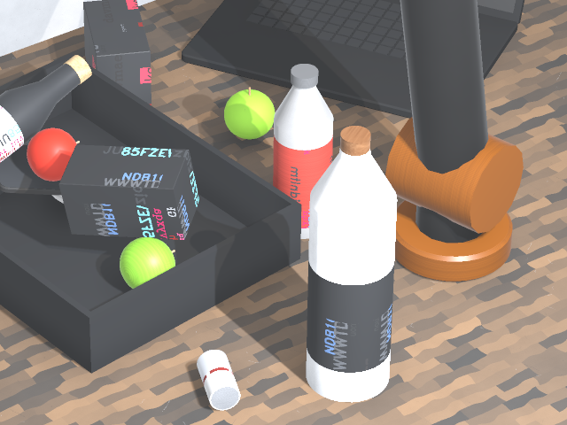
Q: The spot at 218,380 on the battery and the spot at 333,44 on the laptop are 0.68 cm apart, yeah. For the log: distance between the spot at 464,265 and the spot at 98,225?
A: 0.4 metres
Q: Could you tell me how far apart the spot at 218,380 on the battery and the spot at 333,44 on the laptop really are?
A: About 0.68 metres, going by the photo. Is 0.68 cm a typo?
